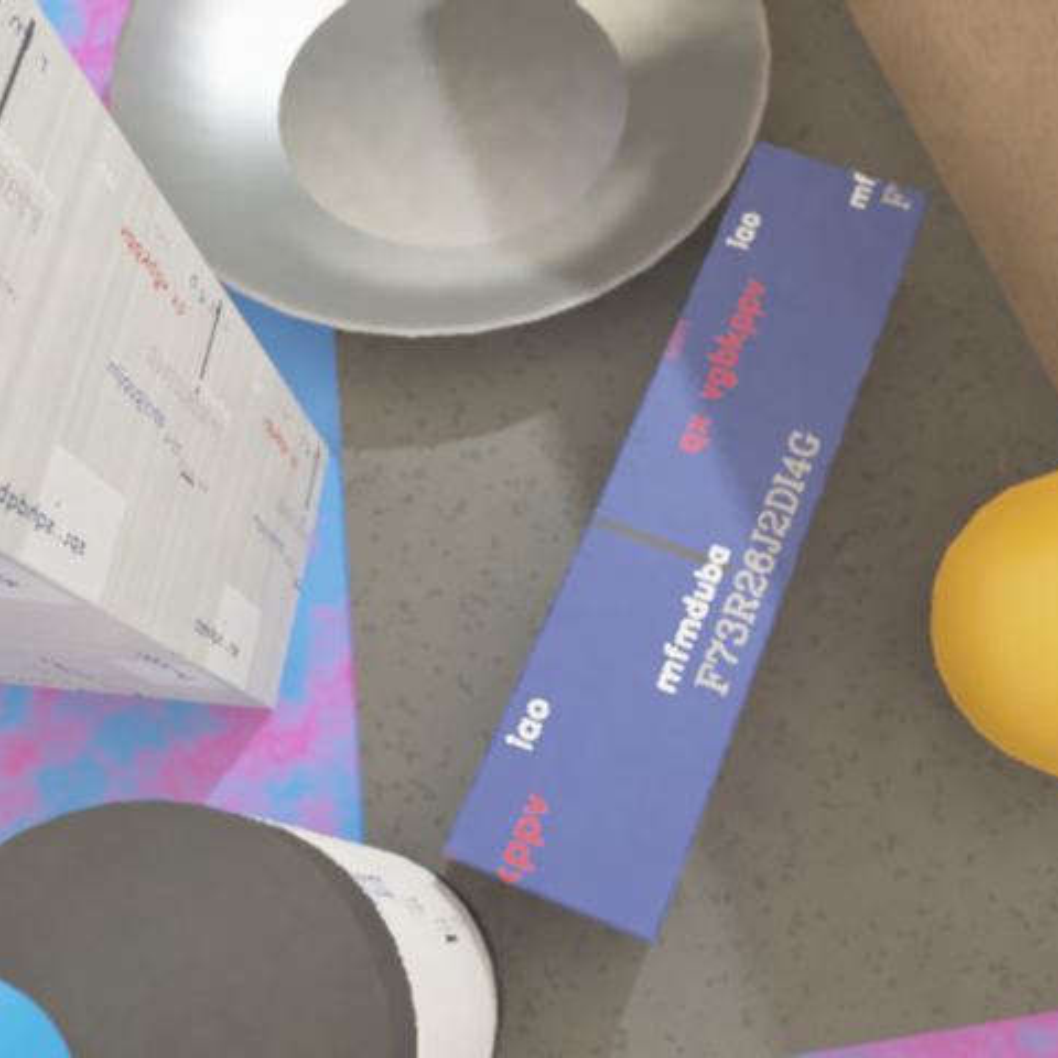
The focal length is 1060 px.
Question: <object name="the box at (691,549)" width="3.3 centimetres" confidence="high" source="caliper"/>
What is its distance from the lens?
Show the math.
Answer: True span = 3.3 cm (as stated)
Endpoints: (605, 491), (790, 570)
Span in pixels = √((790 − 605)² + (570 − 491)²) = 201 px
Depth = focal length × true span ÷ span in pixels = 1060 × 3.3 ÷ 201 = 17.4 cm
